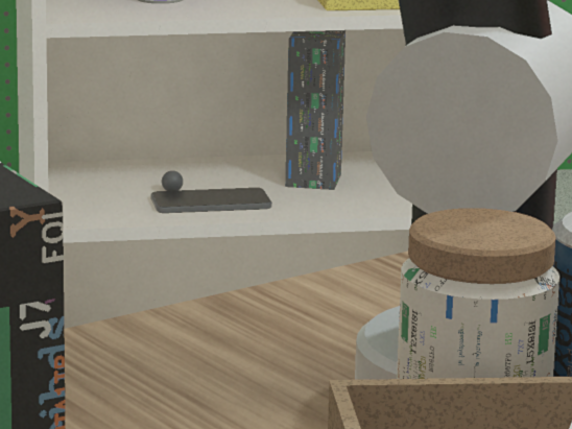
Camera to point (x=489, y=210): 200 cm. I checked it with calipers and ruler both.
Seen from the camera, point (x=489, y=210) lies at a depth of 200 cm.
